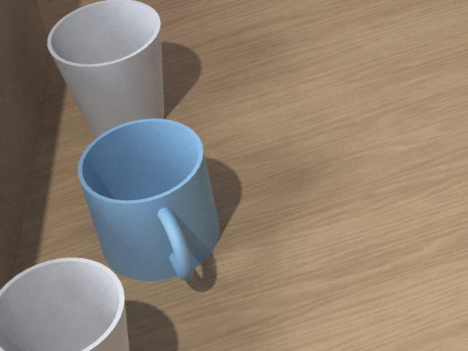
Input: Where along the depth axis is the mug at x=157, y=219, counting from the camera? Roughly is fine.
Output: 75 centimetres
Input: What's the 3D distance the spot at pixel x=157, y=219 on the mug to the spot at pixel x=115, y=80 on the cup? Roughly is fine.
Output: 15 centimetres
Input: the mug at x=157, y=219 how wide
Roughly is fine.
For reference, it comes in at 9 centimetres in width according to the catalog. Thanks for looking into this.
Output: 9 centimetres
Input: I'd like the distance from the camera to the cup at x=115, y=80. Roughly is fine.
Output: 89 centimetres
